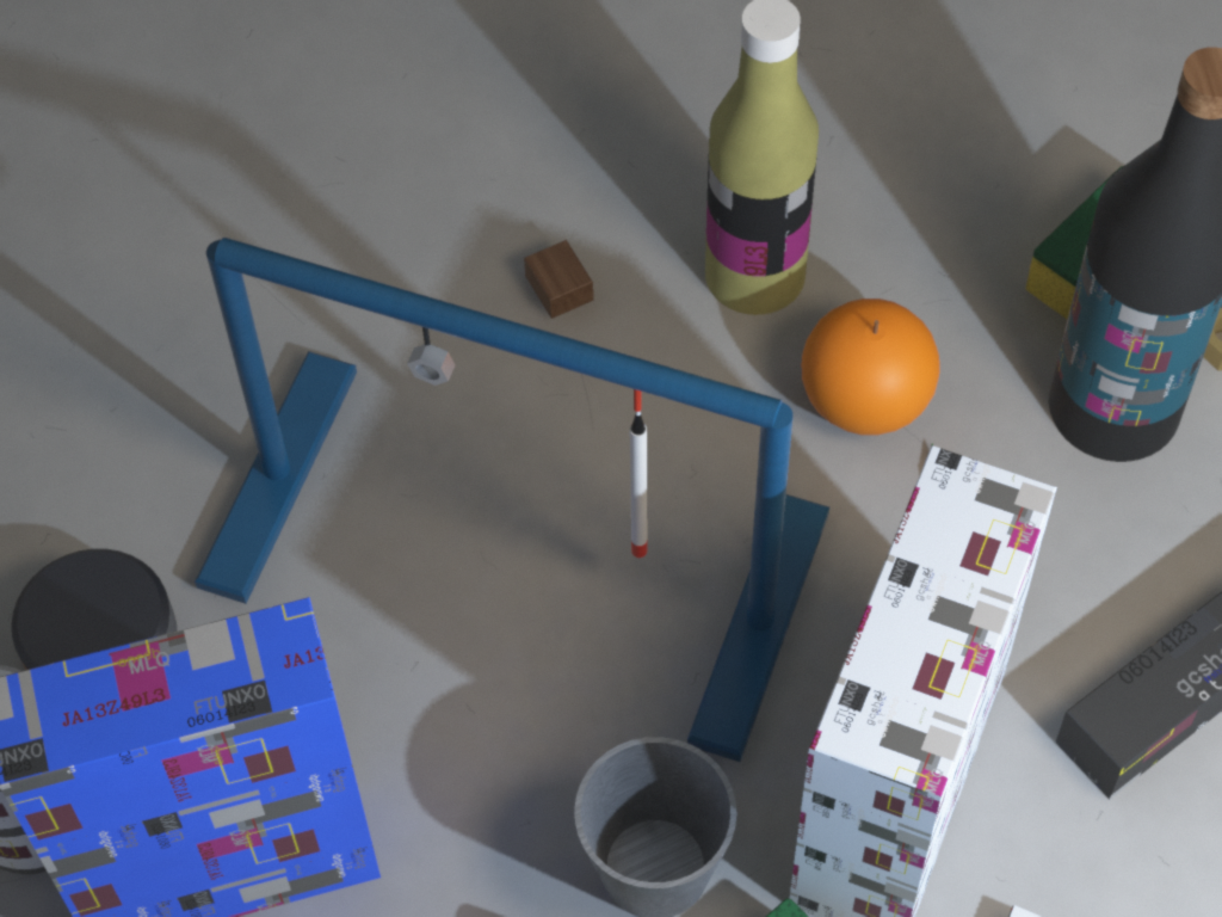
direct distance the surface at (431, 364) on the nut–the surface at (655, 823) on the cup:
27.4 cm
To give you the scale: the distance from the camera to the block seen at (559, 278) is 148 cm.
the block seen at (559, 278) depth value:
148 cm
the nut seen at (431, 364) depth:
124.5 cm
